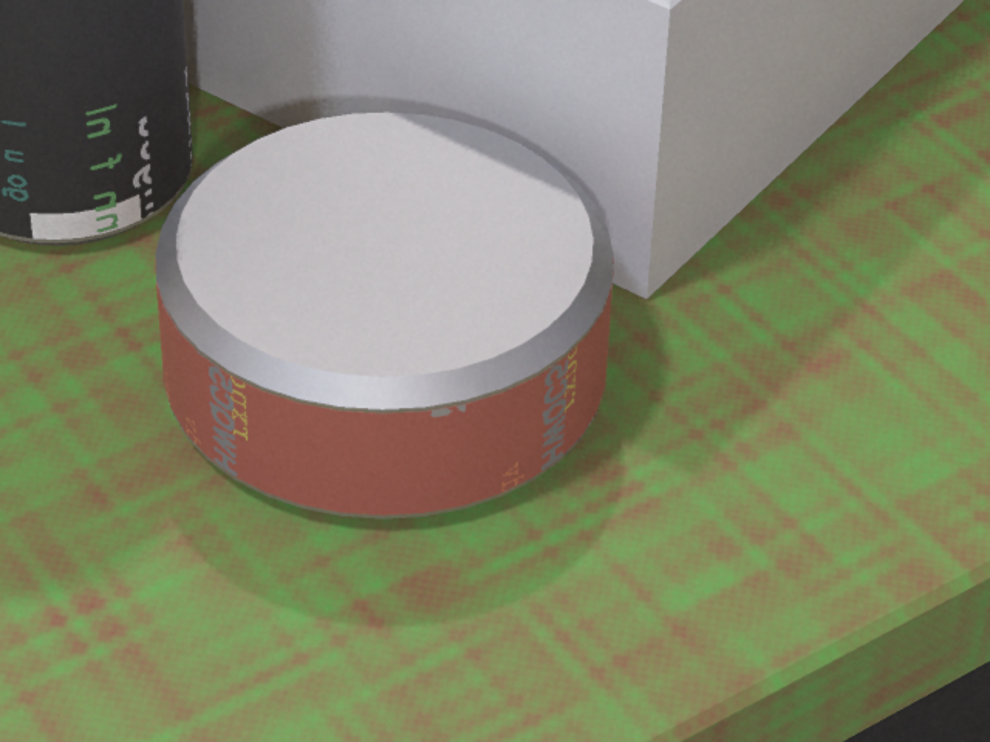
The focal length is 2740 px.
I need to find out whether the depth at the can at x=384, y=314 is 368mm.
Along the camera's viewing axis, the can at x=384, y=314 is 489mm out.
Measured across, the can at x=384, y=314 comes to 82mm.
